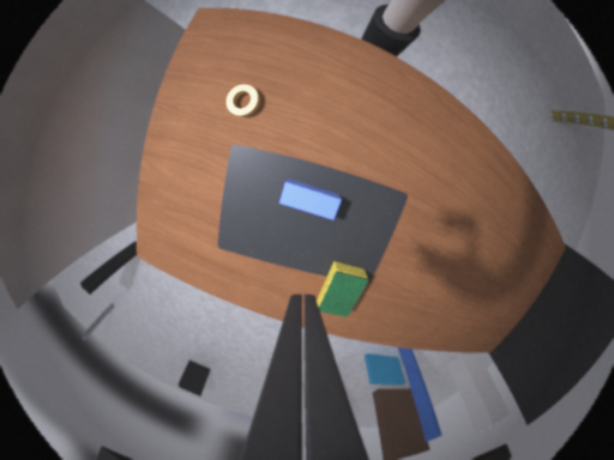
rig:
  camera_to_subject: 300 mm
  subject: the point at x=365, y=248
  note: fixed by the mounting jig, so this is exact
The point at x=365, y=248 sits 300 mm from the camera.
